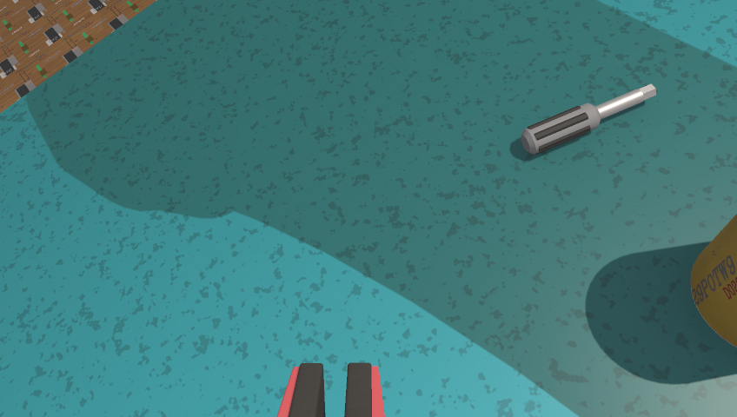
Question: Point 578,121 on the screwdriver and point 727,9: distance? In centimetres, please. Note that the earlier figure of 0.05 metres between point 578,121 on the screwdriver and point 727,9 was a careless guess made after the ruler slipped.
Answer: 16.4

